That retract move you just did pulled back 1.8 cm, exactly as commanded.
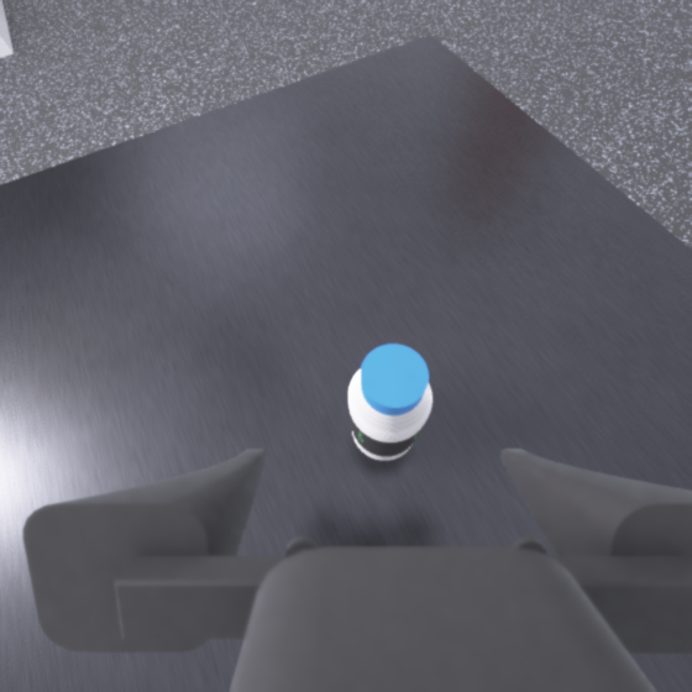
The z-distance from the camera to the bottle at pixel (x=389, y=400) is 16 cm.
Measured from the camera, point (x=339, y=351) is 28 cm away.
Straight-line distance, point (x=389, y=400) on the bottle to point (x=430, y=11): 243.1 cm.
